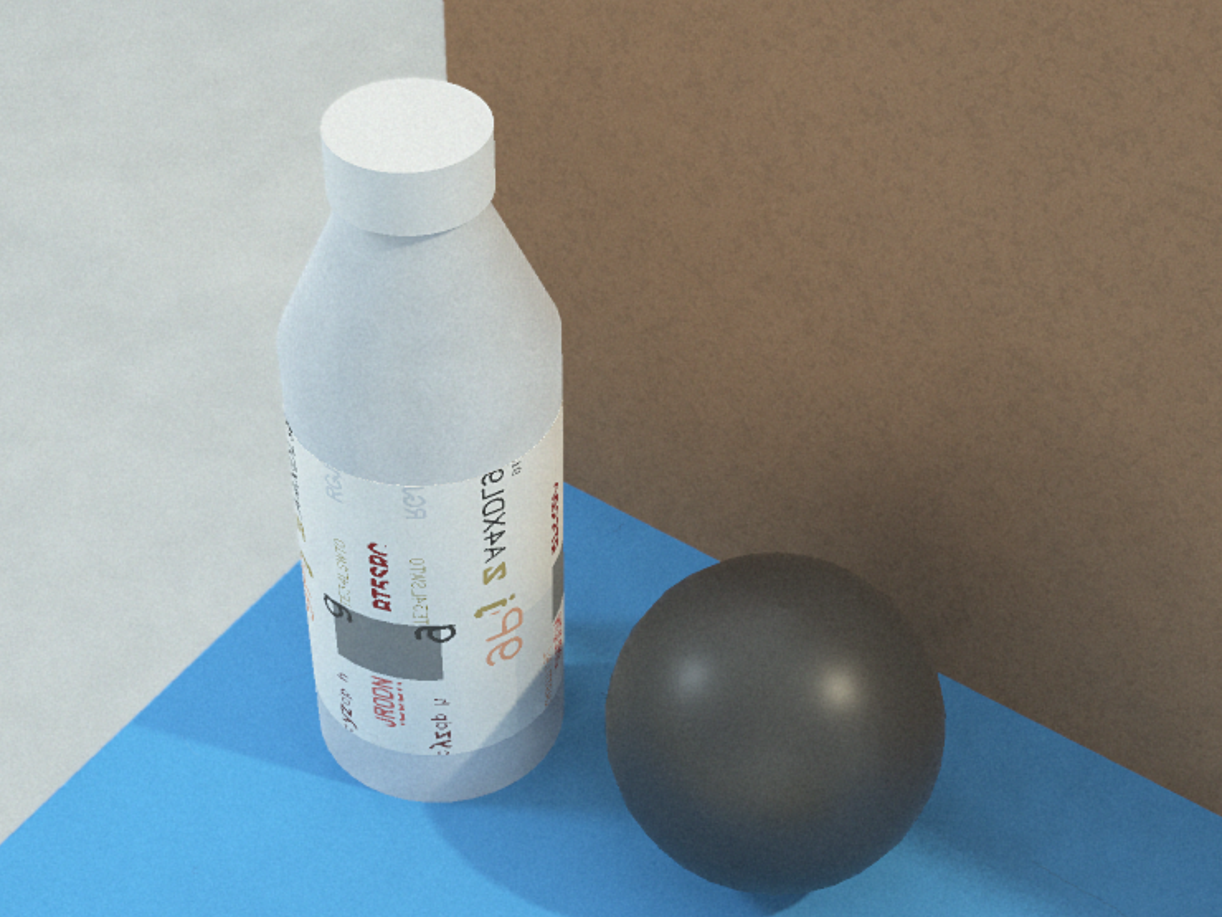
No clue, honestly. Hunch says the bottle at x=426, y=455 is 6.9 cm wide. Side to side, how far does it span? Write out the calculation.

Distance: about 41.9 cm
Opposite edges: (287, 443), (561, 436)
Span in the image = sqrt((561 - 287)^2 + (443 - 436)^2) = 274 px
Focal length: about 2230 px
Actual span = distance * span in the image / focal length = 41.9 * 274 / 2230 = 5.1 cm
